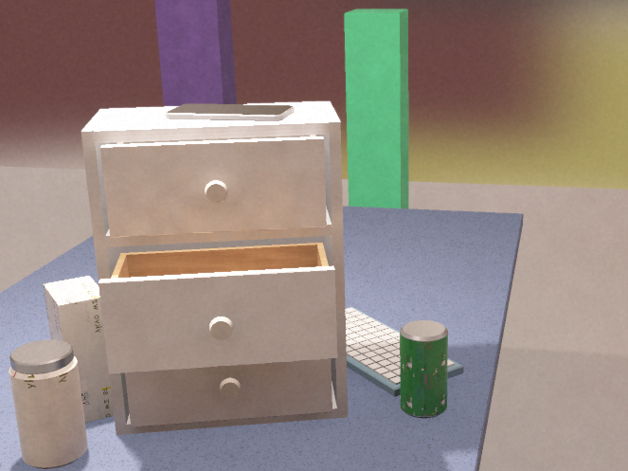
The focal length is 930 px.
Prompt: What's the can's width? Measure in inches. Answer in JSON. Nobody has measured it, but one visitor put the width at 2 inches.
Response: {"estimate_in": 2.5}

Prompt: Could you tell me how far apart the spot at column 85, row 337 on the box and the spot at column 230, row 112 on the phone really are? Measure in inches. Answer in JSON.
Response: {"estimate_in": 14.3}

